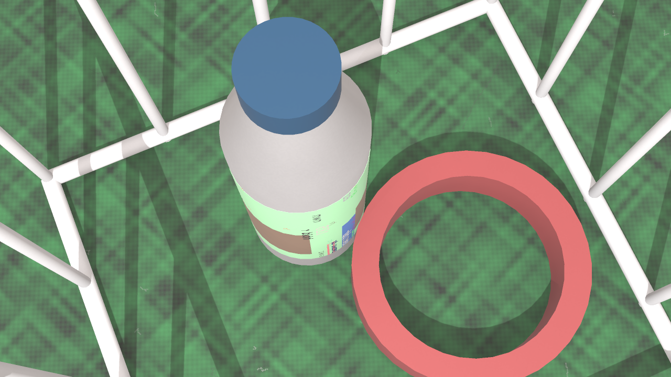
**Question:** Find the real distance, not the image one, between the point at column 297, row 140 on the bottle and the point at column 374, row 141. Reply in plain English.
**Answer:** About 148 mm, straight-line.

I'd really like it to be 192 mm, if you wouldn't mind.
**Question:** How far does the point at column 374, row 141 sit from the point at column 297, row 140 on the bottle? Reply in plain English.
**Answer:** Around 148 mm.

